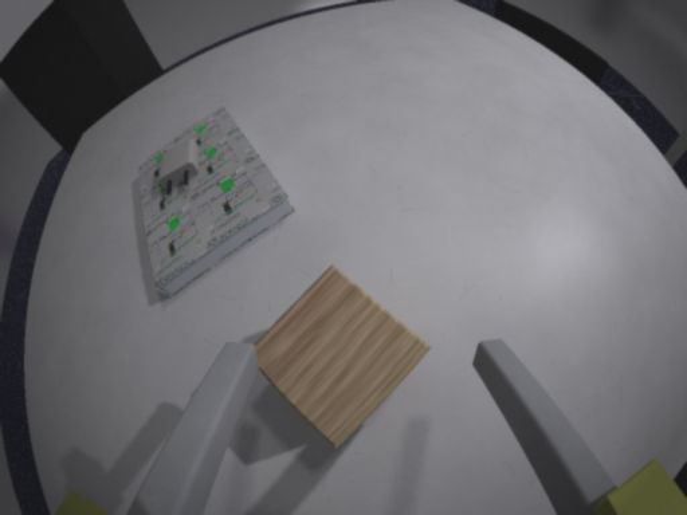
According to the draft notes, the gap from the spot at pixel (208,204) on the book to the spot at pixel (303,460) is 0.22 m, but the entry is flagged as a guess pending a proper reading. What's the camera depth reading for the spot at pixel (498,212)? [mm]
182
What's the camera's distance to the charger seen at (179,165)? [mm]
202
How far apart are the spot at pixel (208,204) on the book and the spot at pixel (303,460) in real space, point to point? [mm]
194
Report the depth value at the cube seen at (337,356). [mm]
105
